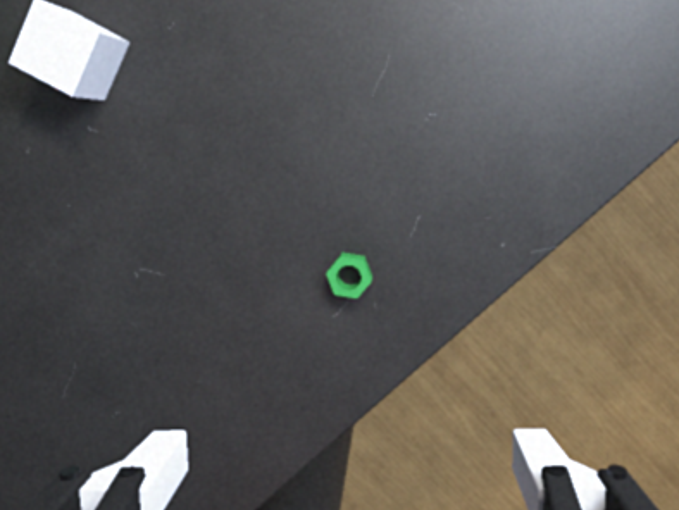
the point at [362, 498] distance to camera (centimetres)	135.5
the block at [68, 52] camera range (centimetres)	35.1
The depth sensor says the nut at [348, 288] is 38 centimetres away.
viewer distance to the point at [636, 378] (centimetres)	119.4
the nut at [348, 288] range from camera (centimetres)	38
